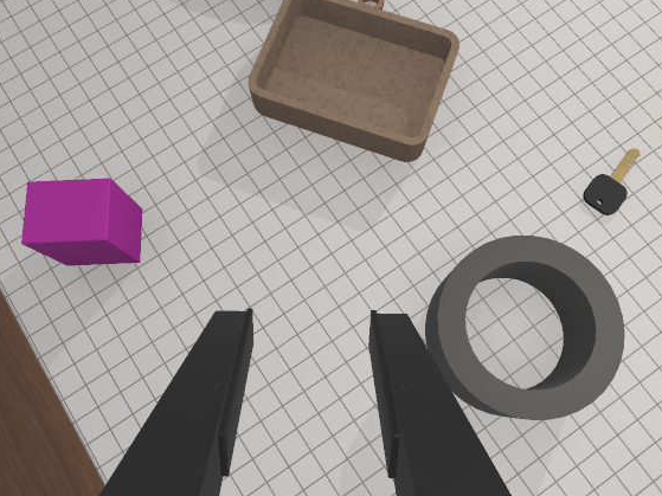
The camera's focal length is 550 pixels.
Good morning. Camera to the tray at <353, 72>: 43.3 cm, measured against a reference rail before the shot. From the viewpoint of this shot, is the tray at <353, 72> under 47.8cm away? yes
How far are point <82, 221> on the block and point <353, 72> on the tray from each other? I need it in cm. 22.9cm
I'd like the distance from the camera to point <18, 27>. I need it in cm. 45.1cm
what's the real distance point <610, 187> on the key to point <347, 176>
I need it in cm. 19.3cm
